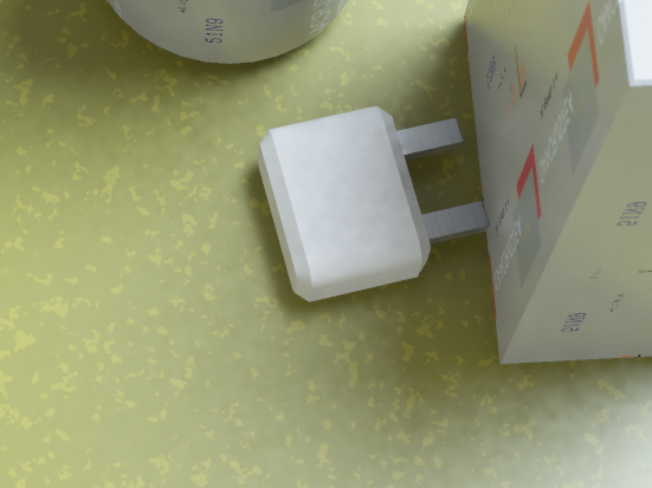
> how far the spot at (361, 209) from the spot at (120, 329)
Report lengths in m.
0.063 meters
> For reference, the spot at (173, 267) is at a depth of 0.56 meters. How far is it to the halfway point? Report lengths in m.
0.28 meters
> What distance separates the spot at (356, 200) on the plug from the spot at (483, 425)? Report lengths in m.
0.061 meters
